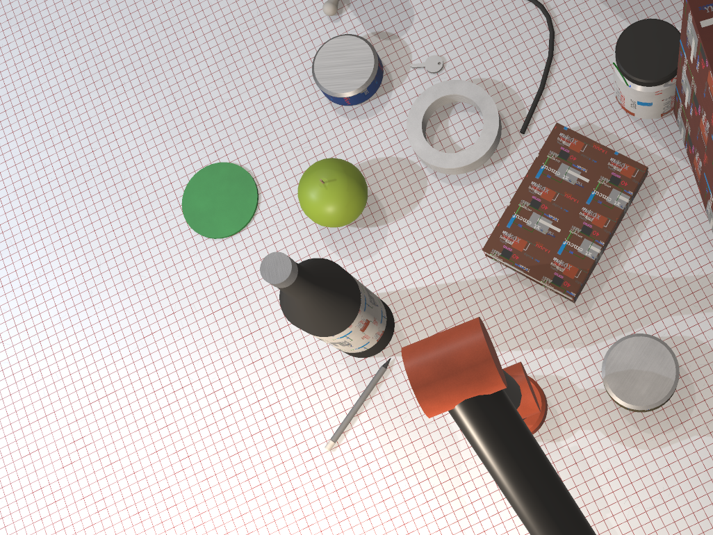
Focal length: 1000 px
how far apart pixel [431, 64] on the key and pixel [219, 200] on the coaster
315 millimeters

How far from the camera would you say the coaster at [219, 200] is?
1250 millimeters

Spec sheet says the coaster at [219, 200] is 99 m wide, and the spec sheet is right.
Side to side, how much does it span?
I think there's been a mix-up: it looks like 99 millimeters, not 99 m.

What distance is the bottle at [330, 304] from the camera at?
982 millimeters

